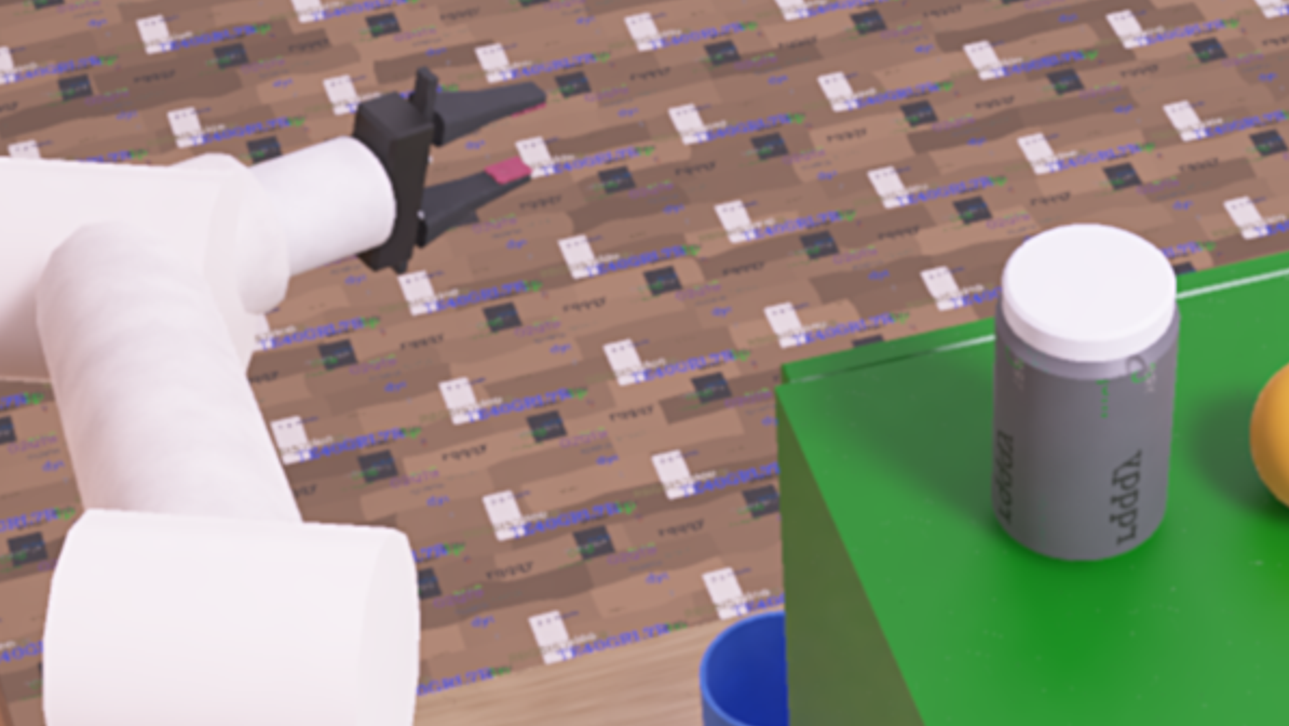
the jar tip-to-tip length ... 0.14 m
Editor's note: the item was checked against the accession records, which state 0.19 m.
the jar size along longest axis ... 0.19 m
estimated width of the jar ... 0.1 m
